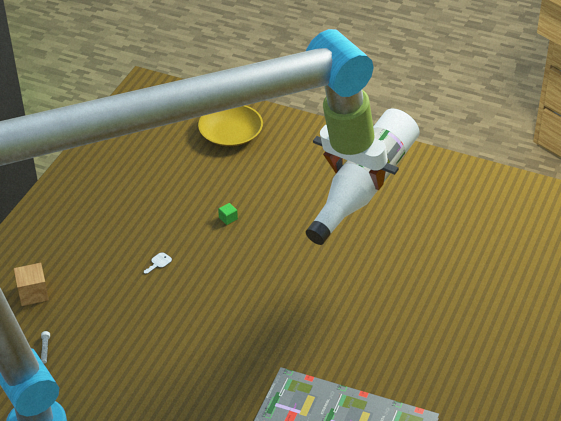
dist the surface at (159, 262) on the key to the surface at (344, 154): 0.4 m.
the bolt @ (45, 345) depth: 1.8 m.
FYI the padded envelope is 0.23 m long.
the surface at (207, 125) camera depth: 2.2 m.
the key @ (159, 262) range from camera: 2 m.
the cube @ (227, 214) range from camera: 2 m.
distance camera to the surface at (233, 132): 2.2 m.
